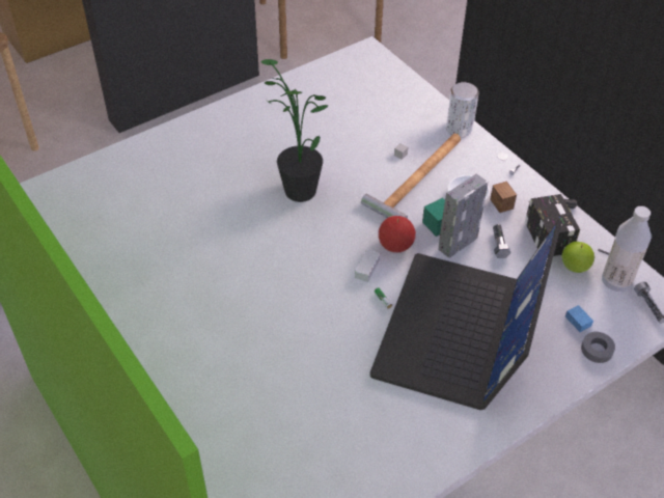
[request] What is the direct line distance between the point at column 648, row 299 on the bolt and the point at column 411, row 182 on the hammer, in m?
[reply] 0.58 meters.
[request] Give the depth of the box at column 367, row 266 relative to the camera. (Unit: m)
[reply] 1.94 meters.
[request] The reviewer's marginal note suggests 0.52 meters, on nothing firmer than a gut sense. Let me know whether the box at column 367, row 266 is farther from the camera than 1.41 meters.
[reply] Yes.
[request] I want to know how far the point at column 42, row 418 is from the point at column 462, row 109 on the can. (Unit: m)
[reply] 1.39 meters.
